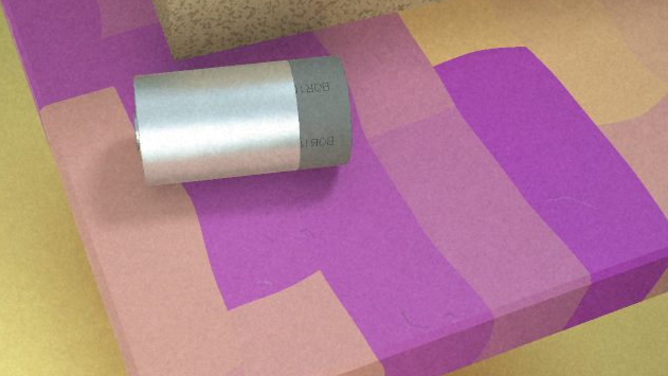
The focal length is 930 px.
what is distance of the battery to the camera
0.262 meters.
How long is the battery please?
0.061 meters.
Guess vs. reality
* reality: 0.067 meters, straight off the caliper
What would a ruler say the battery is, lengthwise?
0.067 meters.
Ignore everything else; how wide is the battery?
0.035 meters.
